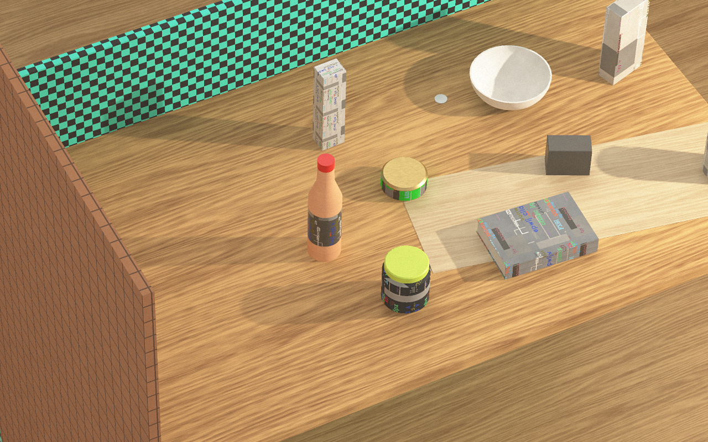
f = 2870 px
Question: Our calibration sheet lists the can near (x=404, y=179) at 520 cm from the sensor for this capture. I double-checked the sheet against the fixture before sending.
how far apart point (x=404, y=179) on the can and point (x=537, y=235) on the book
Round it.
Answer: It comes to 27 cm.

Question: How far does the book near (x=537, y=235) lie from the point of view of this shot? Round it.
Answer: 512 cm from the camera.

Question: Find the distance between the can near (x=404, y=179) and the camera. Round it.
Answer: From what you told me, 520 cm.

